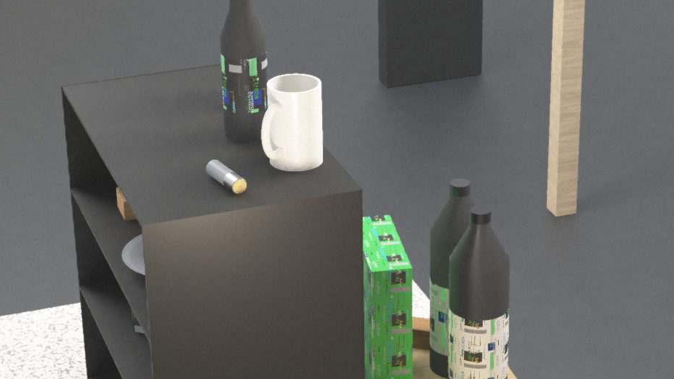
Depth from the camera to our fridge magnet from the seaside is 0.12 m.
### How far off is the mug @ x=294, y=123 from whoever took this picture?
2.22 m

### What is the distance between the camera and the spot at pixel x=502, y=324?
2.58 m

